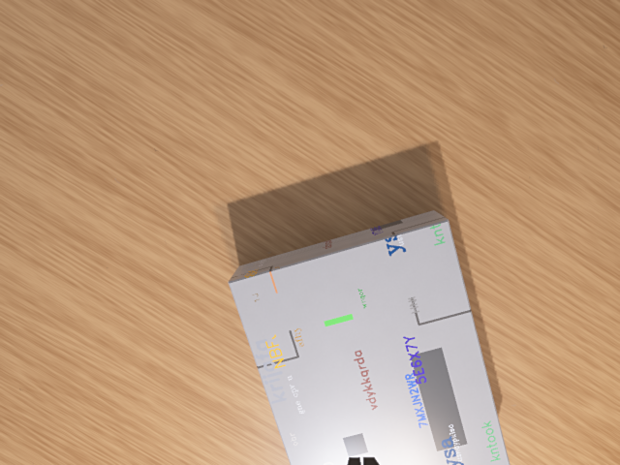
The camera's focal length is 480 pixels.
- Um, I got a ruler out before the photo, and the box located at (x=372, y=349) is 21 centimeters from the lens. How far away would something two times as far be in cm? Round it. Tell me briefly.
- That comes to 42 centimeters.
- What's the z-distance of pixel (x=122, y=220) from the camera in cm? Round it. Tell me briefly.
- Depth: 23 centimeters.
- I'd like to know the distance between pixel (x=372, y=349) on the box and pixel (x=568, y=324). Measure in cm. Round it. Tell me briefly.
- It comes to 10 centimeters.
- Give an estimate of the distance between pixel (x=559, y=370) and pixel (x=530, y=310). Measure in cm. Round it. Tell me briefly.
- Straight line: 4 centimeters.
